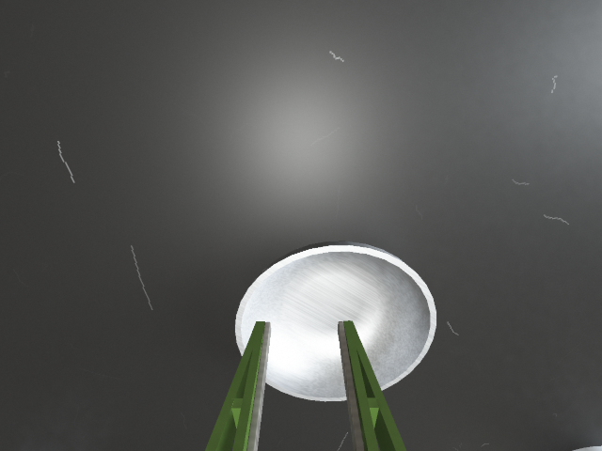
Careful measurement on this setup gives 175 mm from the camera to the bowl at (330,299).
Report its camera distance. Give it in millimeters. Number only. 175
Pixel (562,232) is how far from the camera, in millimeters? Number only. 164
